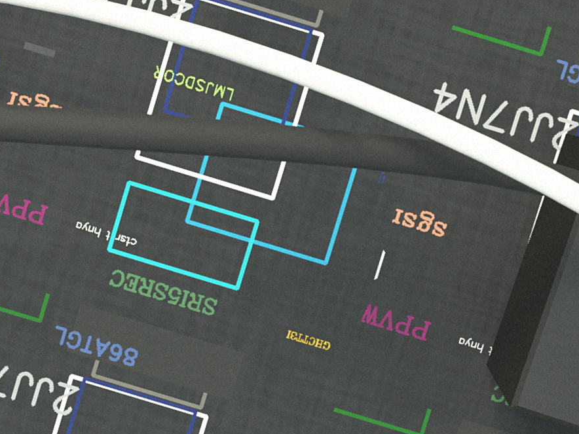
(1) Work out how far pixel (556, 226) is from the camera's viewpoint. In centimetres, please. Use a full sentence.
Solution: Pixel (556, 226) is at a depth of 71.5 cm.
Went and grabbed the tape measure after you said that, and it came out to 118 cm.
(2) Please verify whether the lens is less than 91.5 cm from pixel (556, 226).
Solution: no
